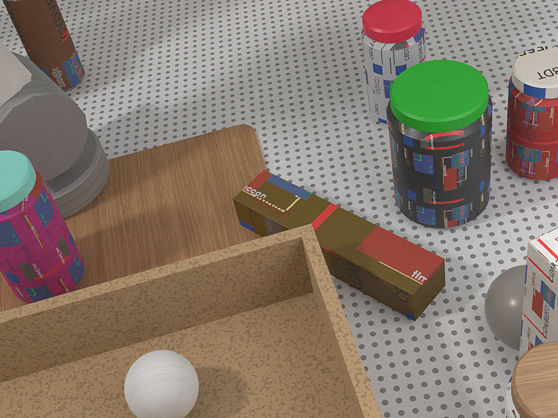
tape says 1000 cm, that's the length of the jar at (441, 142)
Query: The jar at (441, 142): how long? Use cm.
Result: It looks closer to 14.6 cm, so I'd double-check that 1000 cm.
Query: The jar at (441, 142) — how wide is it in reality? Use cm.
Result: Roughly 8.3 cm.
